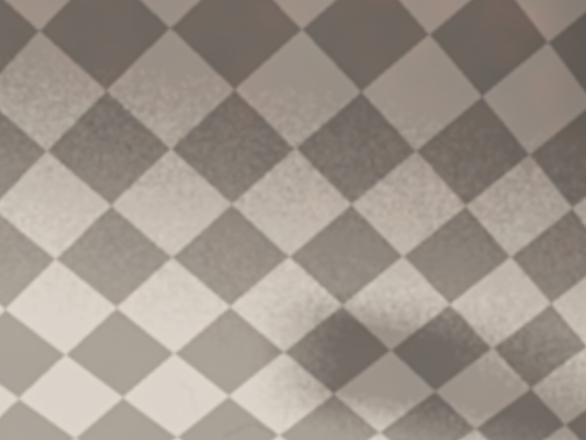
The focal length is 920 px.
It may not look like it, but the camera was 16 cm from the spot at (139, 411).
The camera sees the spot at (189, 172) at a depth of 14 cm.
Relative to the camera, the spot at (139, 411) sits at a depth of 16 cm.
